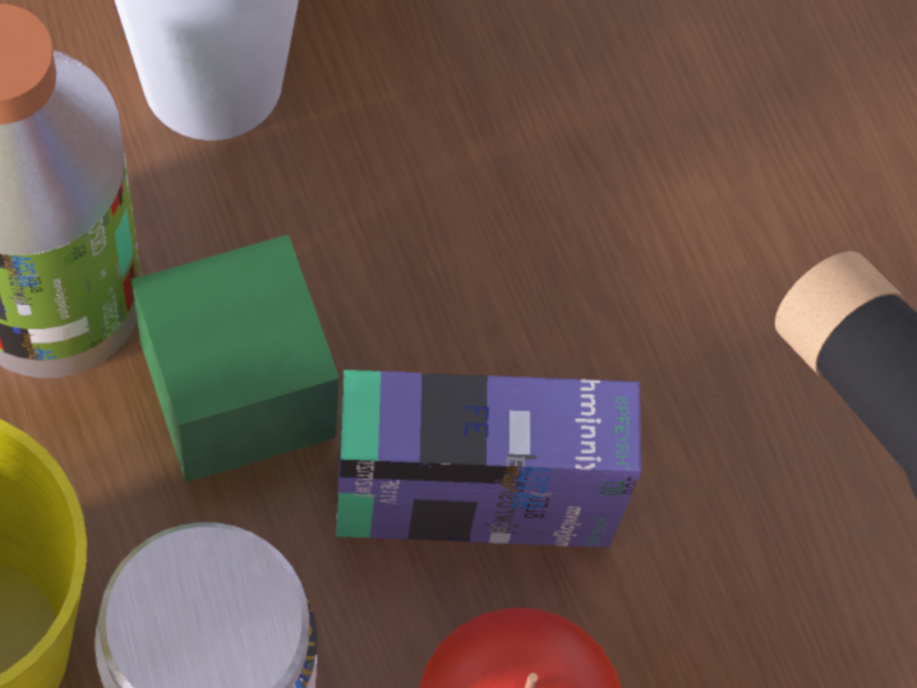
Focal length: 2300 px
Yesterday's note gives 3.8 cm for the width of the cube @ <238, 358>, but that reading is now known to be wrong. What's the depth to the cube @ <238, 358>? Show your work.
Real span: about 5.4 cm
Edge pixels: (154, 382), (322, 332)
Apparent span = sqrt((322 - 154)^2 + (382 - 332)^2) = 175 px
Depth = focal length * real span / apparent span = 2300 * 5.4 / 175 = 71.0 cm
